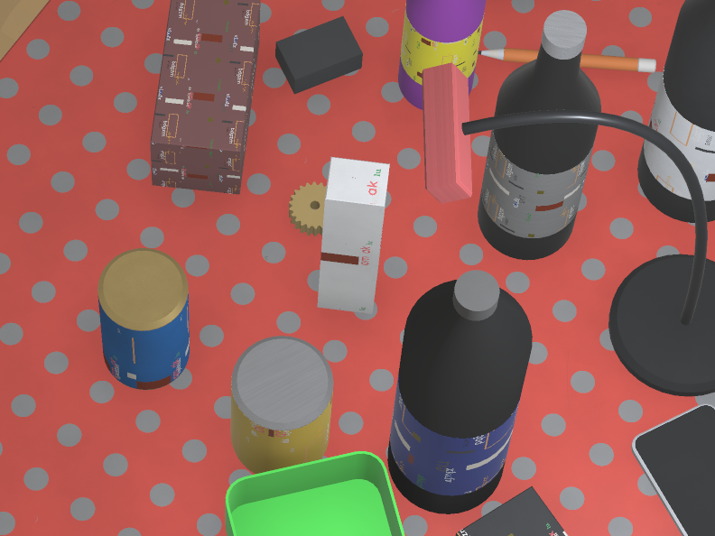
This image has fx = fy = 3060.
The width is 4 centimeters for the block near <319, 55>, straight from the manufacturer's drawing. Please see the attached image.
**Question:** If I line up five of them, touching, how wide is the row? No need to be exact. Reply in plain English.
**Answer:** Going by the figure you gave, it's 20 centimeters.

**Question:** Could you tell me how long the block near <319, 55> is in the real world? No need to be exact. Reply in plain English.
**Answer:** The longest visible dimension of the block near <319, 55> is 6 centimeters.

